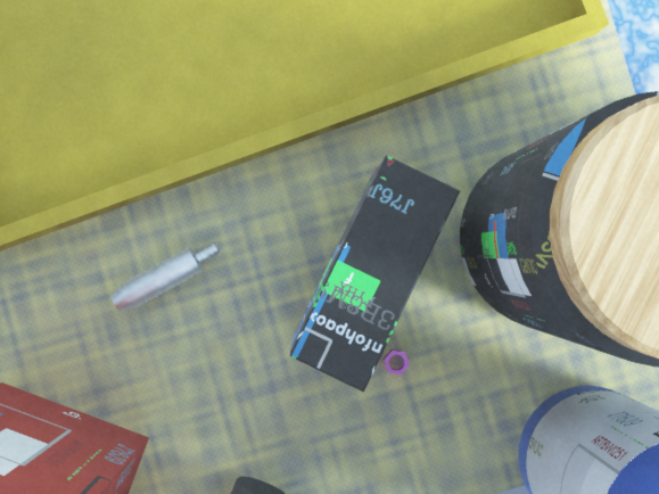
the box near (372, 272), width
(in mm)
That'd be about 30 mm.
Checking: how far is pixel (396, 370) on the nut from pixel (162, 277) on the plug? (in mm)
That's roughly 107 mm.
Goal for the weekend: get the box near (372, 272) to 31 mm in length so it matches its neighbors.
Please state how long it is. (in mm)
I'd put the box near (372, 272) at 78 mm.
